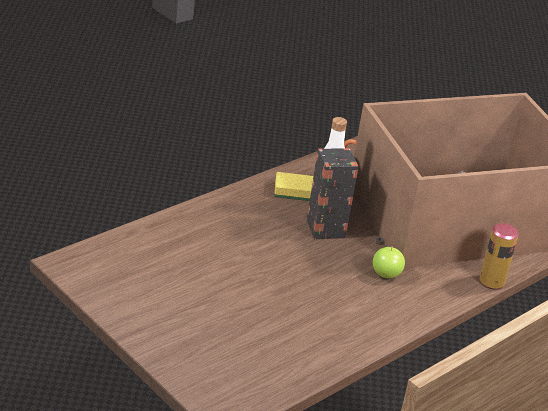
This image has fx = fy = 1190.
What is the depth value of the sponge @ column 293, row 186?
2.62 m.
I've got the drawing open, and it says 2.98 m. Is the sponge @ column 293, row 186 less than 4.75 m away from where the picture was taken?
Yes.
